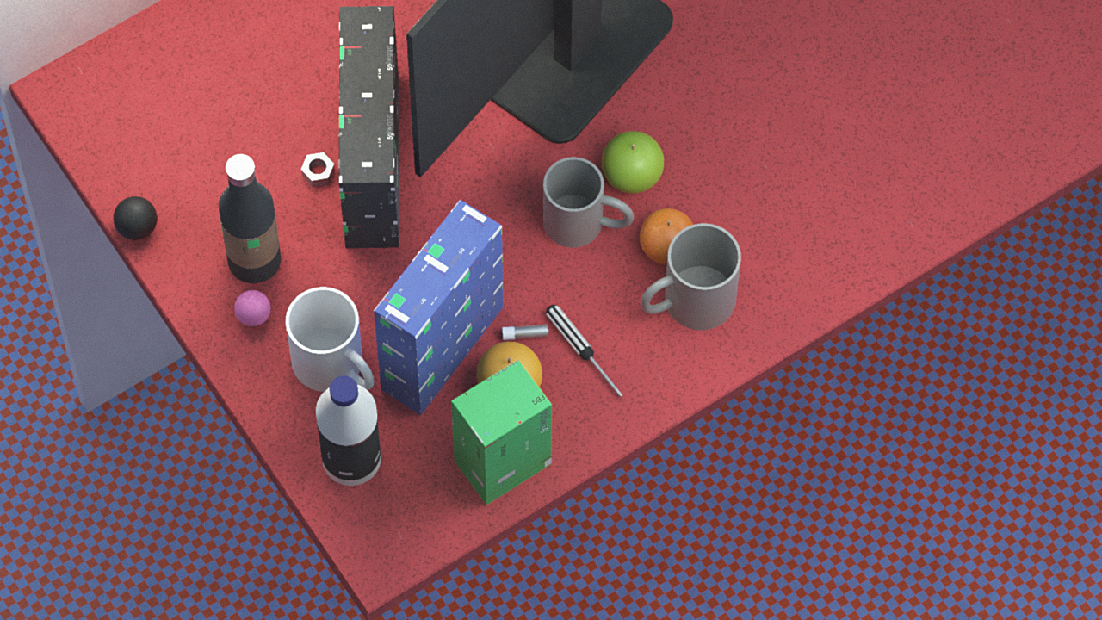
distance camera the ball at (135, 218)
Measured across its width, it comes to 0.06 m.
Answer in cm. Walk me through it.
True size ≈ 6.0 cm (your figure)
Opposite edges: (113, 218), (157, 218)
Apparent size = 157 - 113 = 44 px
Focal length ≈ 3920 px
Depth = focal length × true size / apparent size = 3920 × 6.0 / 44 = 534.5 cm
